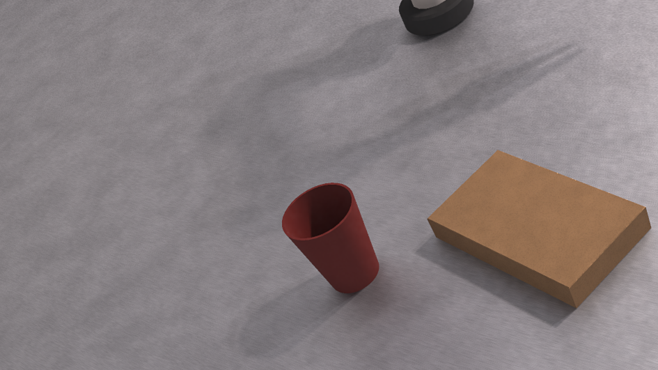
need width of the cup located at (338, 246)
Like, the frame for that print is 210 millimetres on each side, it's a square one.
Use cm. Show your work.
Depth ≈ 110.4 cm
Opposite edges: (309, 261), (360, 216)
Size in the image = √((360 - 309)² + (261 - 216)²) = 68 px
Focal length ≈ 960 px
Real size = depth × size in the image / focal length = 110.4 × 68 / 960 = 7.8 cm
